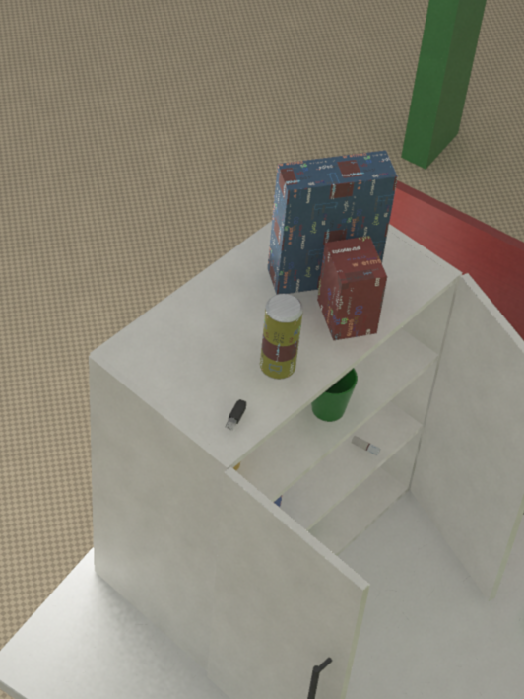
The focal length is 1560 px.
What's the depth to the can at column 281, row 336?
Around 219 cm

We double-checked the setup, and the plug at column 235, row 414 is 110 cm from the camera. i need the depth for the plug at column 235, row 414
110 cm

